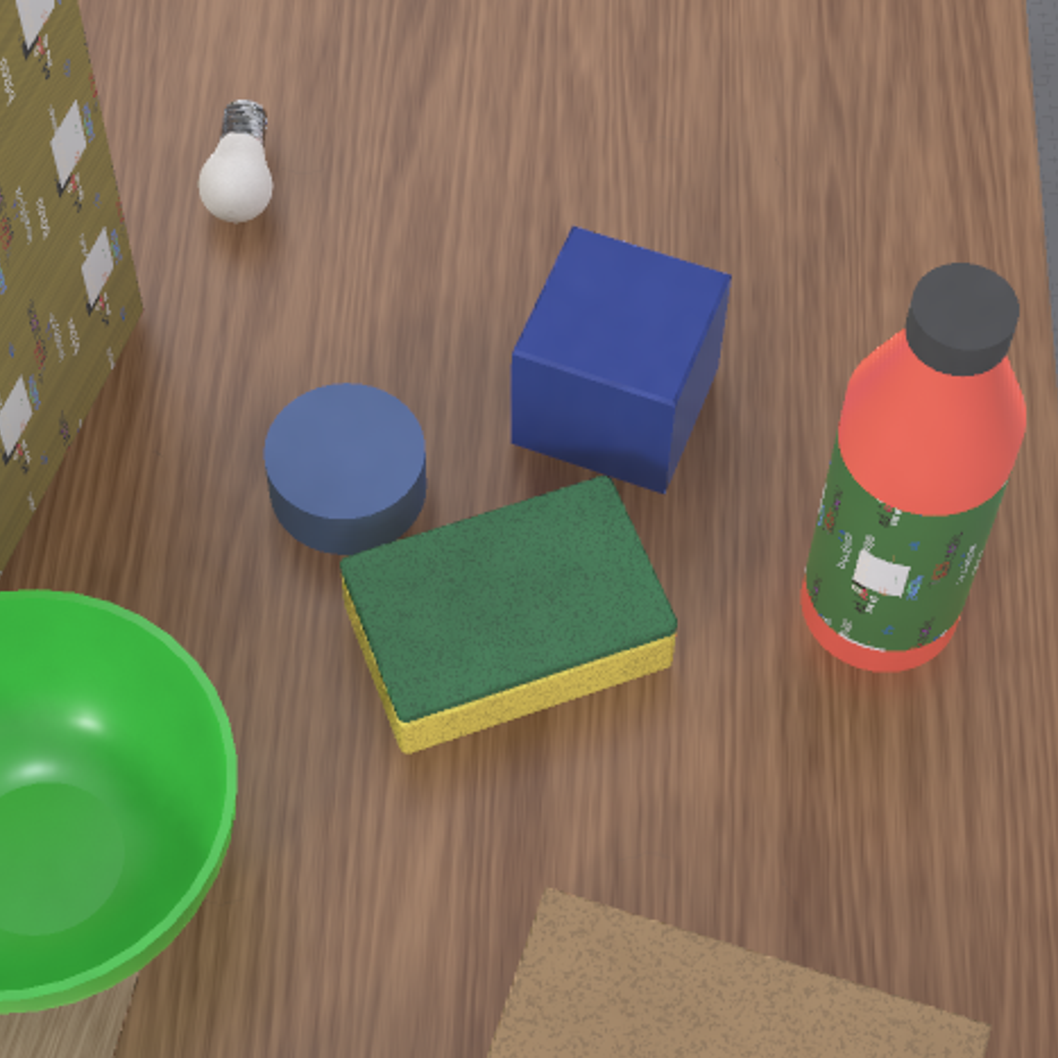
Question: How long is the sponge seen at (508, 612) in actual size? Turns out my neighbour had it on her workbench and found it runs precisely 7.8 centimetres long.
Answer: 7.8 centimetres

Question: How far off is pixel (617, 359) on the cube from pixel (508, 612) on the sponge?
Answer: 7.3 centimetres

